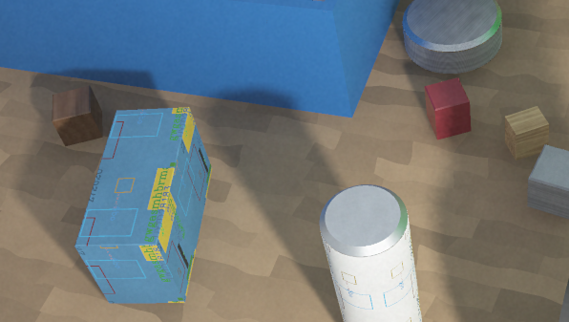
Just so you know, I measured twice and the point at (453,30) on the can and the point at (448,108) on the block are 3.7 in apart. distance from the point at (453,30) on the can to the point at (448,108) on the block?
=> 3.7 in.
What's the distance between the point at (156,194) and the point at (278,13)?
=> About 7 in.
